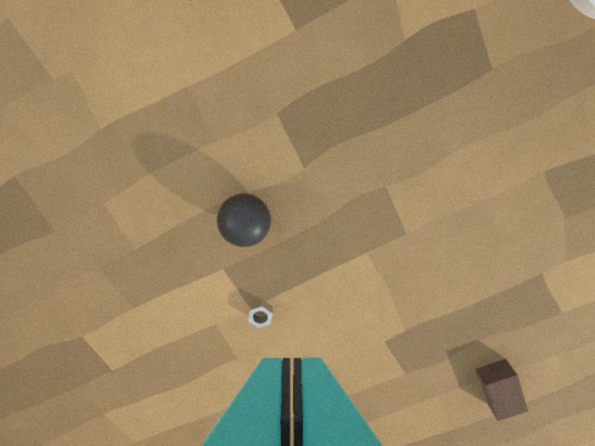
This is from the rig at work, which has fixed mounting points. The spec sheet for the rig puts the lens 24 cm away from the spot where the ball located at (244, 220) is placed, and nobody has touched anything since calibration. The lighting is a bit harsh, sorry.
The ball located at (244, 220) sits 24 cm from the camera.
